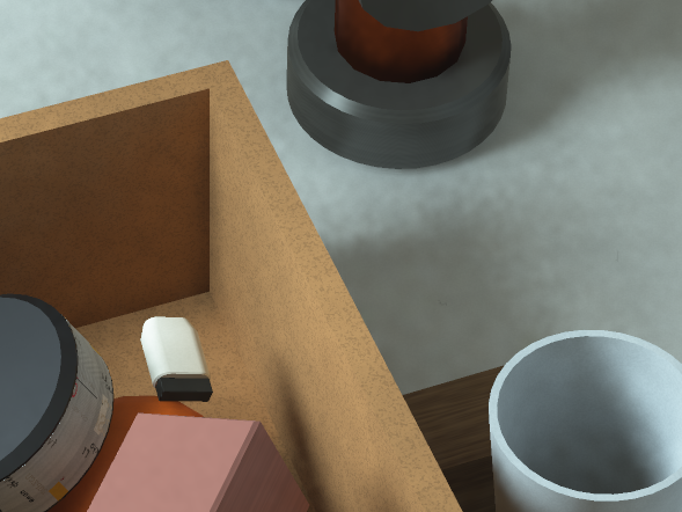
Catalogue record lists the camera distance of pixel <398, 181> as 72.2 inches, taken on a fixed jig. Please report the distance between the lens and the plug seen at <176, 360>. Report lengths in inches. approximately 63.1 inches
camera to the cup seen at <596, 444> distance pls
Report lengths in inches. approximately 64 inches
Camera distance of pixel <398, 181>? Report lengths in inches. 72.2 inches
